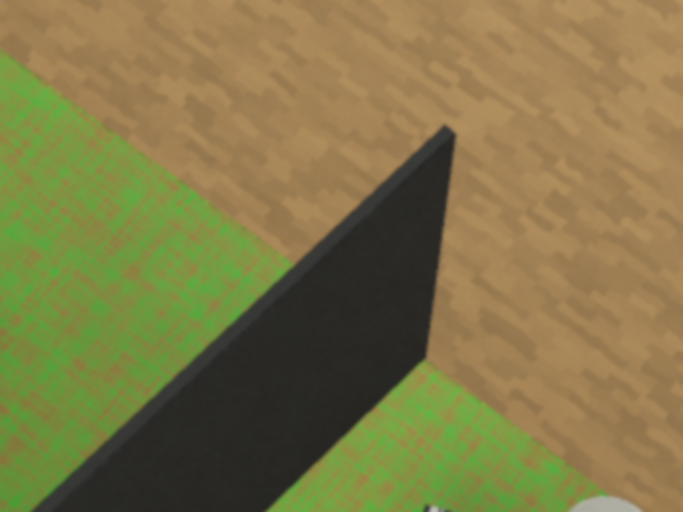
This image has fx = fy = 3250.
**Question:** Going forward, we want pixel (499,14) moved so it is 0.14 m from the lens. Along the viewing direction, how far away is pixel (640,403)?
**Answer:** 2.83 m

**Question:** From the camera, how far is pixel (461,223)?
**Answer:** 2.89 m

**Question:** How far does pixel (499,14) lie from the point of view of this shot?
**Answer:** 2.97 m

